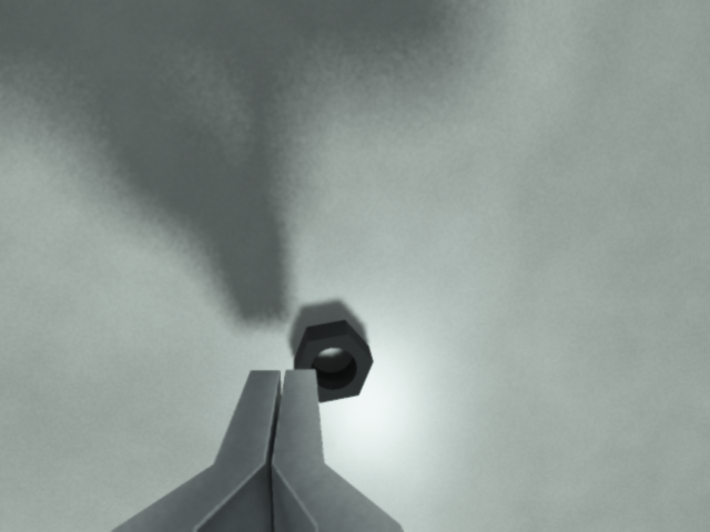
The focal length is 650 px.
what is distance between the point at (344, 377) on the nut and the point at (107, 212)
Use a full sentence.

In the real scene, the point at (344, 377) on the nut and the point at (107, 212) are separated by 6.5cm, point to point.

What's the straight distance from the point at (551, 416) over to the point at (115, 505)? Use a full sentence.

Measured point to point, the point at (551, 416) and the point at (115, 505) are 11.3cm apart.

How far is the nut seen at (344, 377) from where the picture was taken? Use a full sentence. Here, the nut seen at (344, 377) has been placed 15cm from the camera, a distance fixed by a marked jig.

The camera is separated from the nut seen at (344, 377) by 15cm.

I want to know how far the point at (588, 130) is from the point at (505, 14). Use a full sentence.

The point at (588, 130) and the point at (505, 14) are 3.1cm apart.

